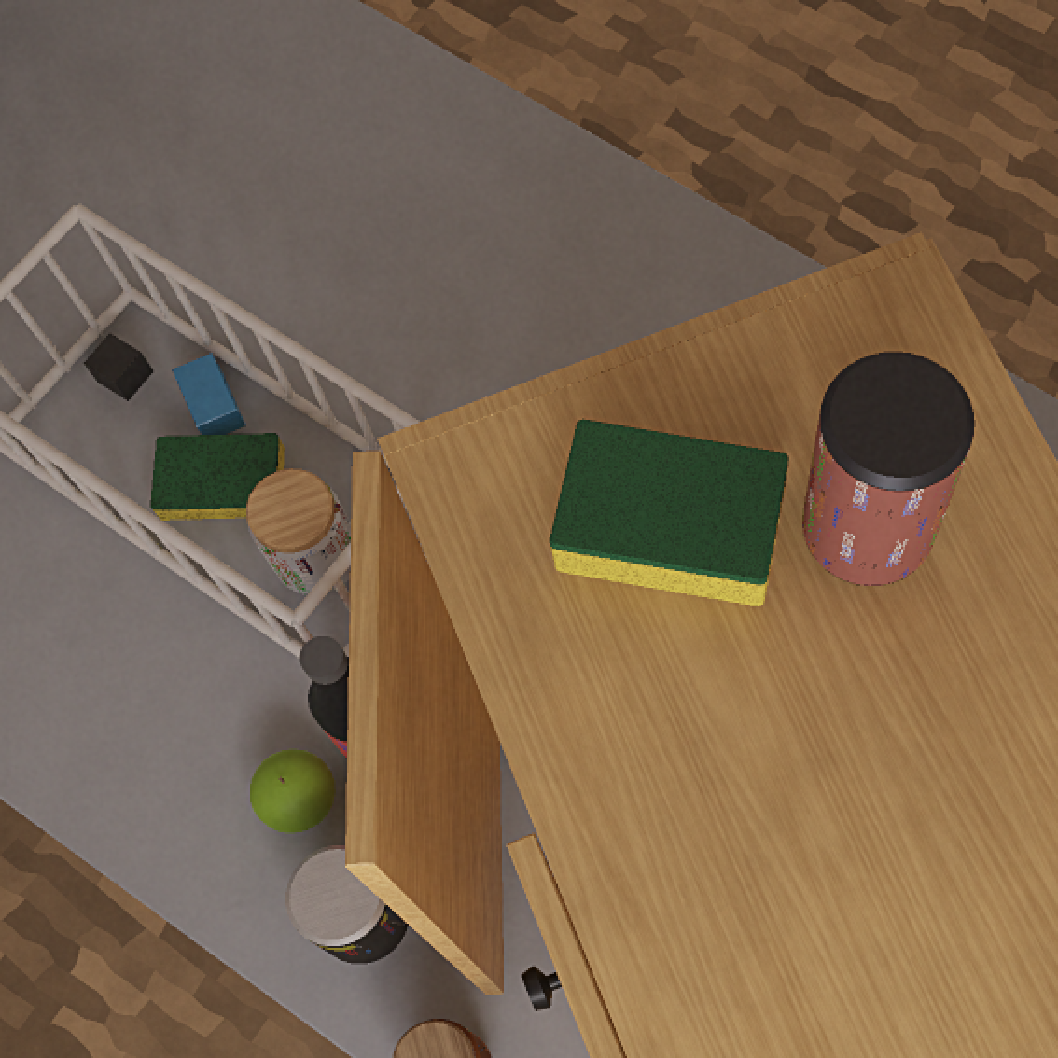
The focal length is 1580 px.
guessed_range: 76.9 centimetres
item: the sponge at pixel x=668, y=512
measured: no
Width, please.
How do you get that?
Distance ≈ 76.0 cm
Endpoints: (654, 586), (681, 435)
Size in the image = √((681 − 654)² + (586 − 435)²) = 153 px
Physical size = distance × size in the image ÷ focal length = 76.0 × 153 ÷ 1580 = 7.4 cm
